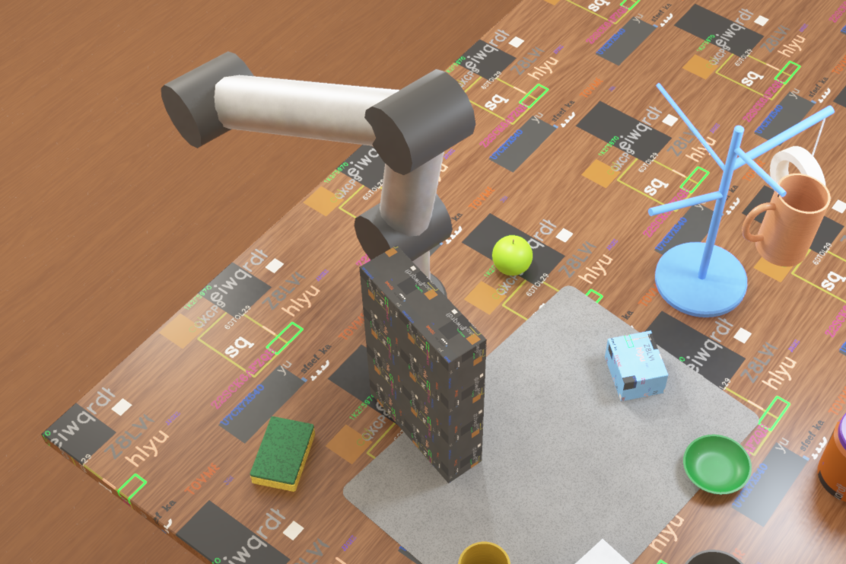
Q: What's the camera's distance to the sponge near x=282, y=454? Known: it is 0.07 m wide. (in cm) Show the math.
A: Physical size = 7.0 cm (your figure)
Edges: (260, 445), (305, 461)
Size in the image = sqrt((305 - 260)^2 + (461 - 445)^2) = 48 px
Focal length: about 1280 px
Distance from the camera = focal length * physical size / size in the image = 1280 * 7.0 / 48 = 186.7 cm
